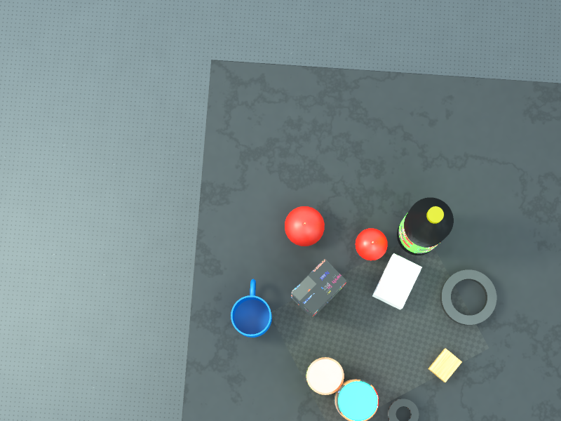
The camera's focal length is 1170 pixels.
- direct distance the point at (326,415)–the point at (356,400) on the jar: 0.5 feet
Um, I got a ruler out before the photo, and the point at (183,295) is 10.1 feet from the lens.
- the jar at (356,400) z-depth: 7.6 feet
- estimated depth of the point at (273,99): 8.3 feet
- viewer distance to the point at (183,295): 10.1 feet
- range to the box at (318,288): 7.6 feet
